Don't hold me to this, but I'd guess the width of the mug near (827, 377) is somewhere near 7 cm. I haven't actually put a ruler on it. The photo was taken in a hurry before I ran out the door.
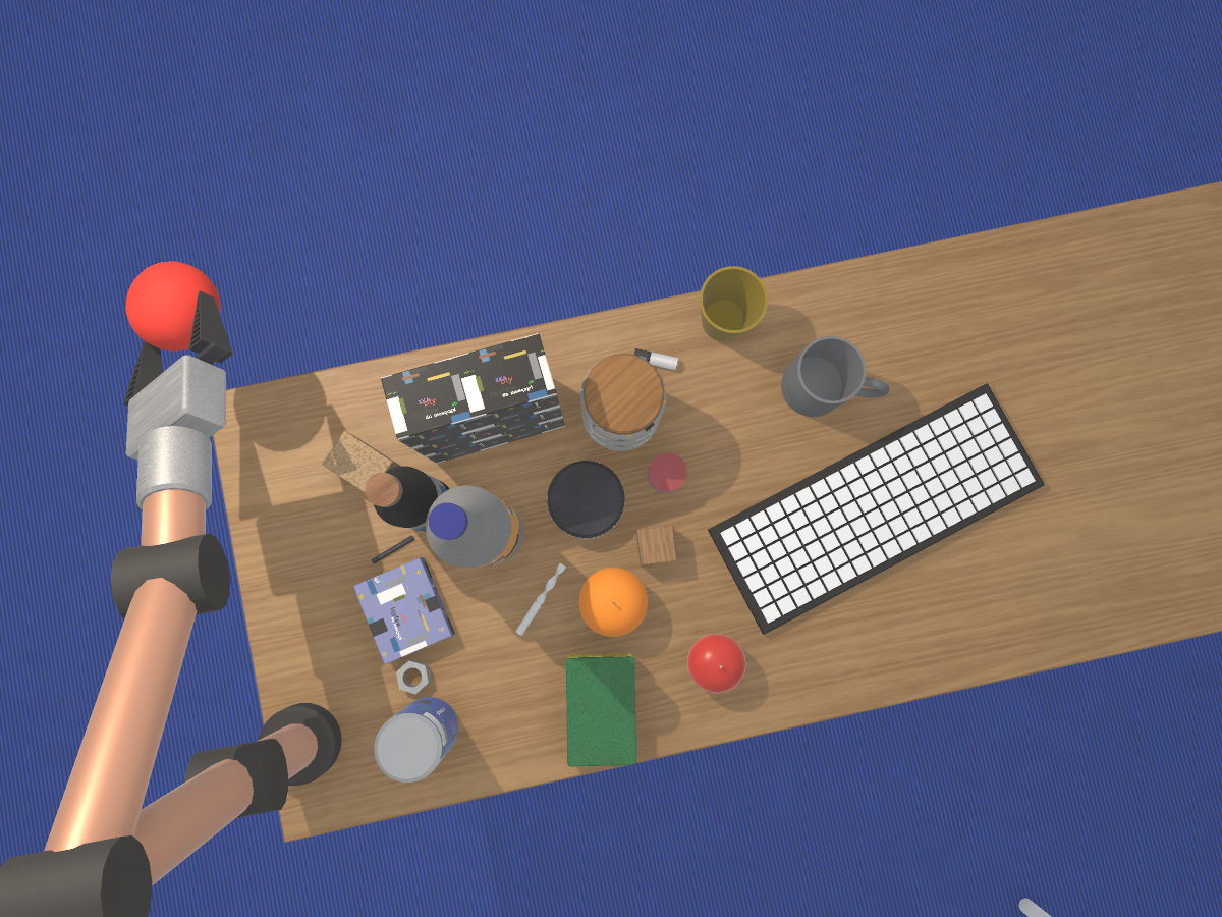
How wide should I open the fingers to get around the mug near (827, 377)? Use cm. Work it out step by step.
Distance from the camera ~ 104.7 cm
Endpoints: (781, 389), (865, 362)
Size in pixels = sqrt((865 - 781)**2 + (389 - 362)**2) = 88 px
Focal length ~ 970 px
Physical size = distance from the camera * size in pixels / focal length = 104.7 * 88 / 970 = 9.5 cm
